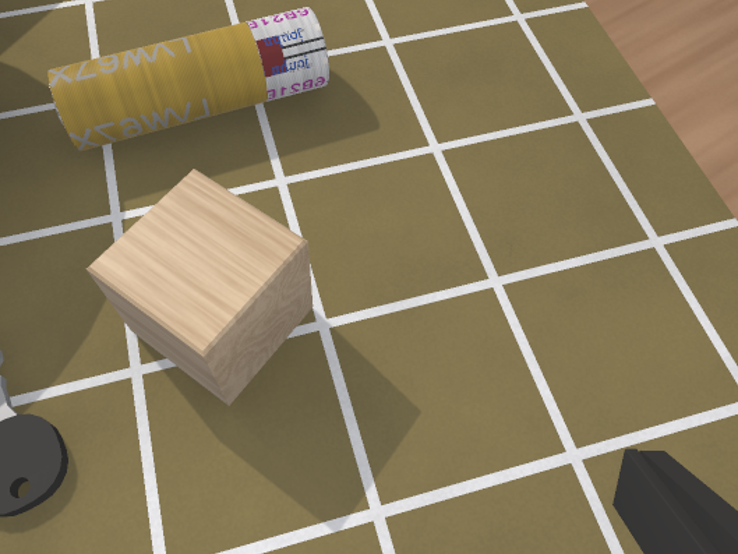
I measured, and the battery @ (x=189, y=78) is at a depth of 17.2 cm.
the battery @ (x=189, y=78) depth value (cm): 17.2
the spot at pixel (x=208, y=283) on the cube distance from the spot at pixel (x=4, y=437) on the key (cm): 6.3
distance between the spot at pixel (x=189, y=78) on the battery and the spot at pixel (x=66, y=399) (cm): 9.4
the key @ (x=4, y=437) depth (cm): 13.6
